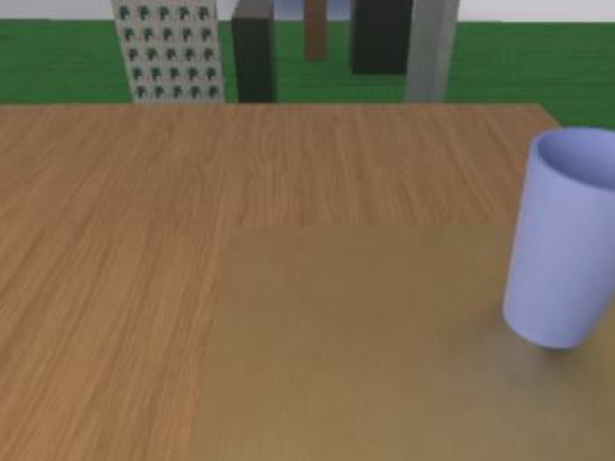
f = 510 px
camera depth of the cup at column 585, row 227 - 23 cm
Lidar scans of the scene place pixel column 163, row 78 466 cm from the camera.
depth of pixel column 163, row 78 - 466 cm
